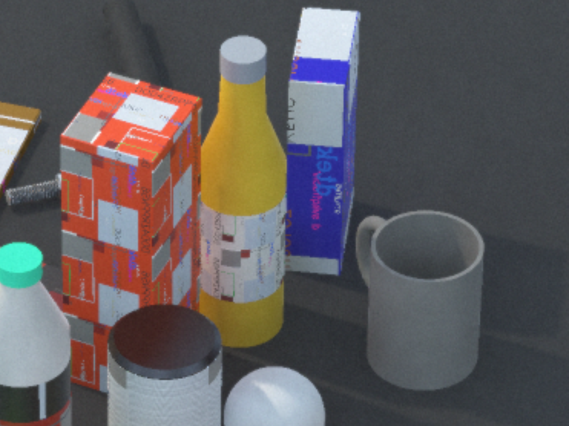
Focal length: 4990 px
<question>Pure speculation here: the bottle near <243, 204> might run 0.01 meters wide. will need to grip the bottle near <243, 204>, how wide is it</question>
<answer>Close to 0.06 meters.</answer>
